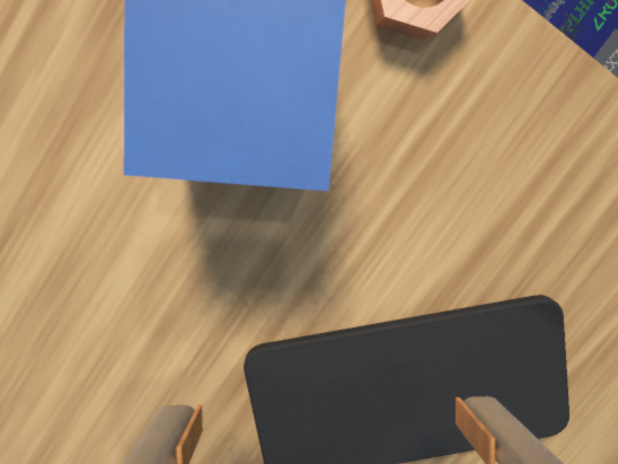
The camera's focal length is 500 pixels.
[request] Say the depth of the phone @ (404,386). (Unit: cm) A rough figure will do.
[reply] approx. 25 centimeters
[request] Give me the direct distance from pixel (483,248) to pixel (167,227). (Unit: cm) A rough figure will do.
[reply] approx. 15 centimeters
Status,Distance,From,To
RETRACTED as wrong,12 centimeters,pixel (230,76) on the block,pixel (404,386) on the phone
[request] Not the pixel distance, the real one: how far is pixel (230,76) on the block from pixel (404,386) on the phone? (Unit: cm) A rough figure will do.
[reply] approx. 18 centimeters
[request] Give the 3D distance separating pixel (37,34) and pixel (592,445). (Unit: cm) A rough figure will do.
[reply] approx. 34 centimeters
